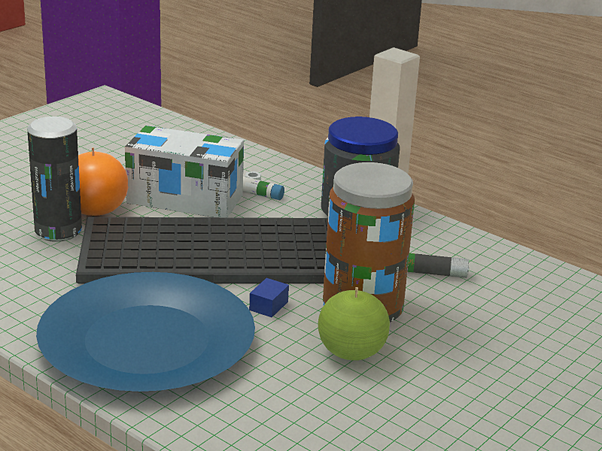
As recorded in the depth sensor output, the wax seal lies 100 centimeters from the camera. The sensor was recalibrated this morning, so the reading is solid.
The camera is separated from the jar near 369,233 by 110 centimeters.
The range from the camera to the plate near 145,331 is 113 centimeters.
